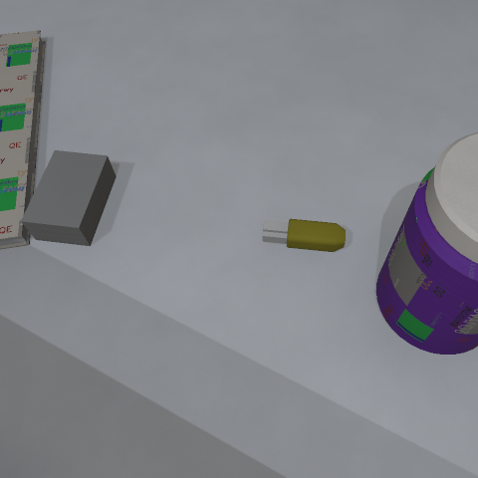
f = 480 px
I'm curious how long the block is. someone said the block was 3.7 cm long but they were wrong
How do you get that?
Depth ≈ 29.5 cm
Opposite edges: (52, 241), (85, 154)
Apparent size = √((85 - 52)² + (241 - 154)²) = 93 px
Real size = depth × apparent size / focal length = 29.5 × 93 / 480 = 5.7 cm
